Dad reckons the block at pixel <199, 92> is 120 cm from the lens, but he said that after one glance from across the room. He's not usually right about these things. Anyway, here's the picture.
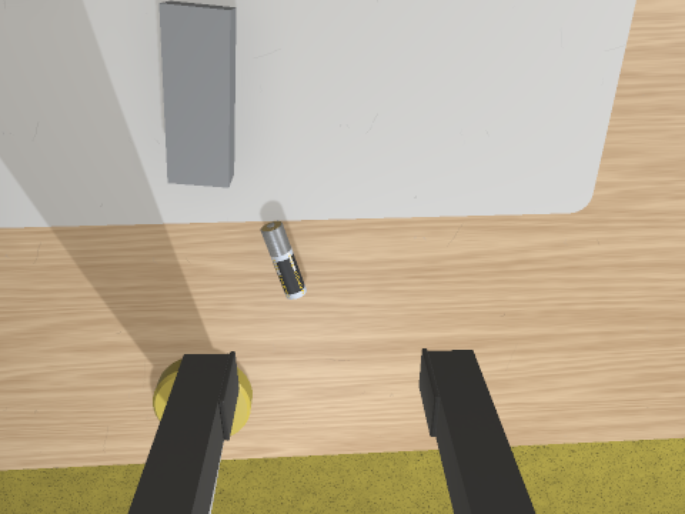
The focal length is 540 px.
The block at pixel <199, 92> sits 36 cm from the camera.
